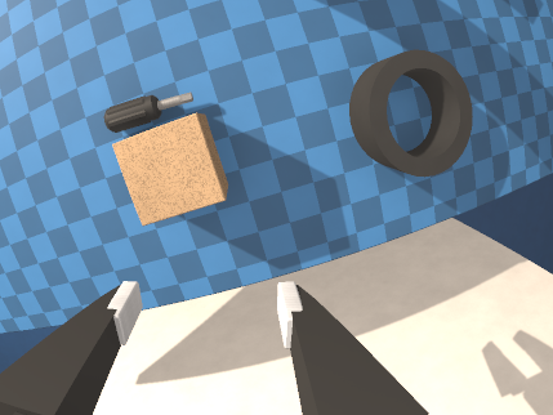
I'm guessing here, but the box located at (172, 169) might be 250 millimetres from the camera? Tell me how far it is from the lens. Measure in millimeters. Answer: 221
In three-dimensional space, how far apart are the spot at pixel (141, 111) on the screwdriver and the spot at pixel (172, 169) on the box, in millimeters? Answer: 67
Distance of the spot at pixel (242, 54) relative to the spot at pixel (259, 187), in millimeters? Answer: 121
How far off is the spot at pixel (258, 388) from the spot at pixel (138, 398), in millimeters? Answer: 232
